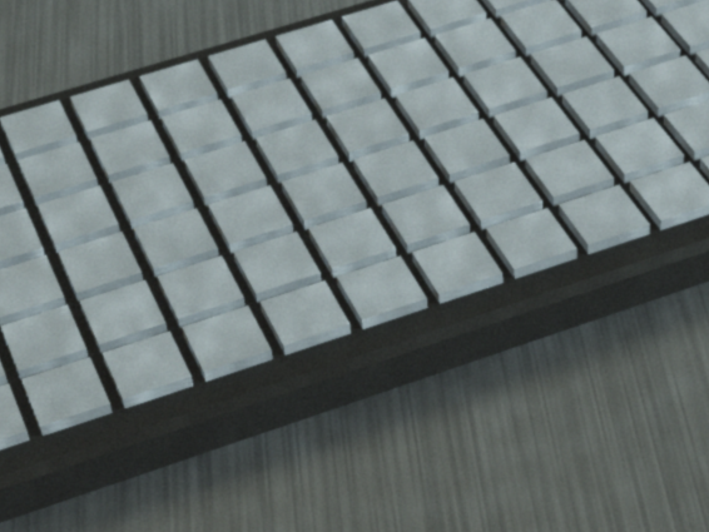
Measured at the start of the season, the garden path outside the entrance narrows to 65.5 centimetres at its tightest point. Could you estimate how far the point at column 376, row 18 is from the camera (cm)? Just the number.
56.3
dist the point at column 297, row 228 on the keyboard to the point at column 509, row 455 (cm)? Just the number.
8.1
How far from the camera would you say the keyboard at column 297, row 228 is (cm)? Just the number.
50.7
